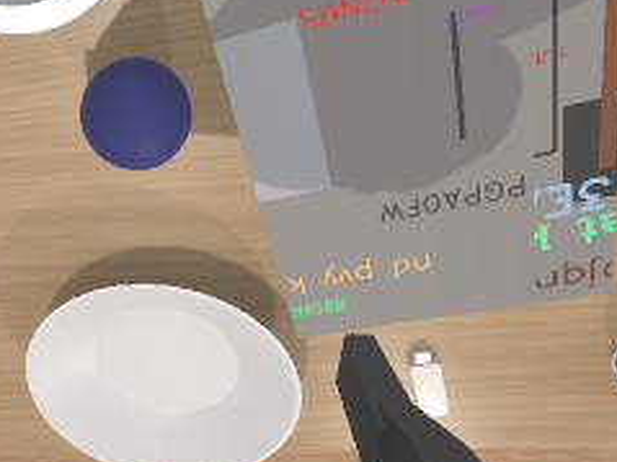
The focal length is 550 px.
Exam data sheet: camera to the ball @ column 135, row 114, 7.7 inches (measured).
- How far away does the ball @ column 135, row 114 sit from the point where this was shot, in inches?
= 7.7
